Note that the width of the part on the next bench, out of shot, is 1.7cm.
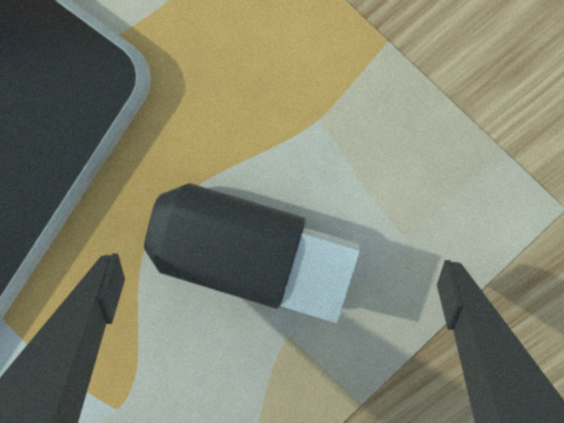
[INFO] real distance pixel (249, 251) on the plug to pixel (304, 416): 6cm
